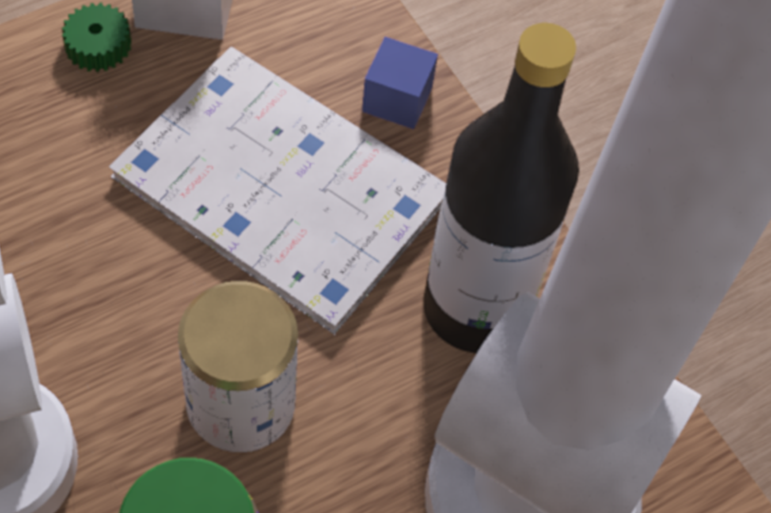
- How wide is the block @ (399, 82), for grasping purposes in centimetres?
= 4.8
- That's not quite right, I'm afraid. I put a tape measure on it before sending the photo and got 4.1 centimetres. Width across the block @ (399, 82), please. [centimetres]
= 4.1
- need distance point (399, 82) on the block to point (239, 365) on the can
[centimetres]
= 25.2
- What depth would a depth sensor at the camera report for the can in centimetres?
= 71.8
